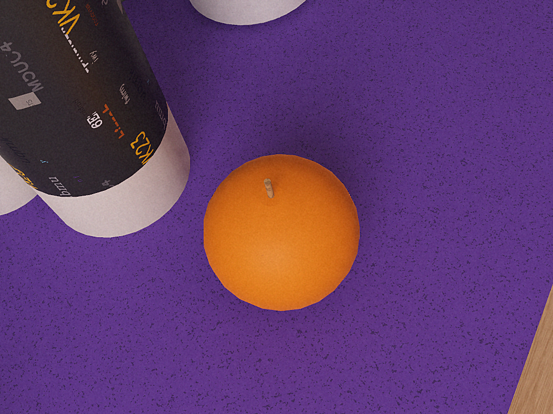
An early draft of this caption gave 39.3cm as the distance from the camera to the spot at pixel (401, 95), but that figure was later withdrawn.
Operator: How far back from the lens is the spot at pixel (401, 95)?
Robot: Maybe 30.8cm.
